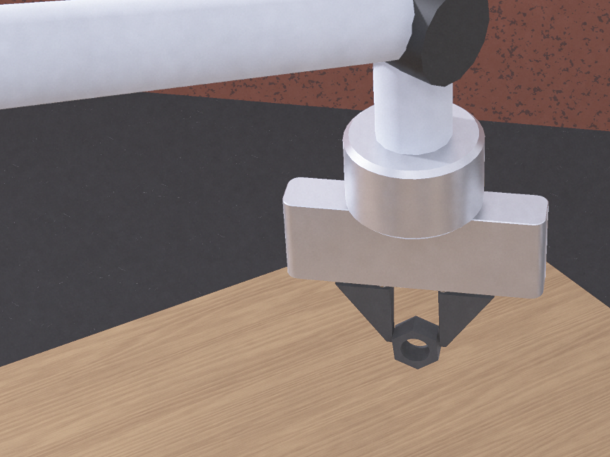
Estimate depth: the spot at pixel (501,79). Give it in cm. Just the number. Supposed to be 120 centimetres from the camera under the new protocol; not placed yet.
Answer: 308.3
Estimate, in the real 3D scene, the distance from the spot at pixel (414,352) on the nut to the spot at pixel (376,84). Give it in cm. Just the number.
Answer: 19.2
